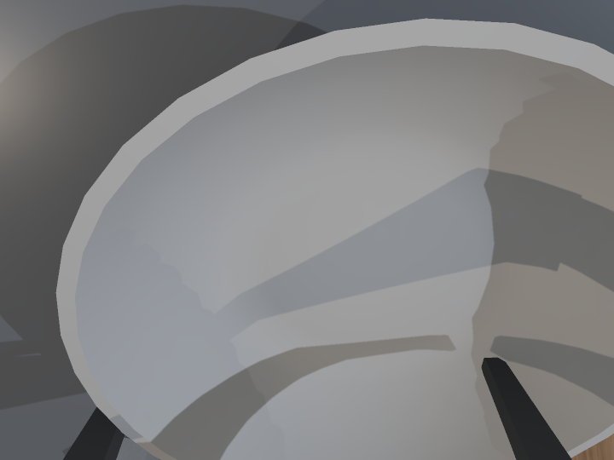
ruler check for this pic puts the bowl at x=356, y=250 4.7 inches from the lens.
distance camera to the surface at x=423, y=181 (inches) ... 4.3
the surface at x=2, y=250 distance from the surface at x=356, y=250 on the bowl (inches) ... 3.7
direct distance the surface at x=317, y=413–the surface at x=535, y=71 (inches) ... 4.5
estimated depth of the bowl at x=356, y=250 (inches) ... 4.7
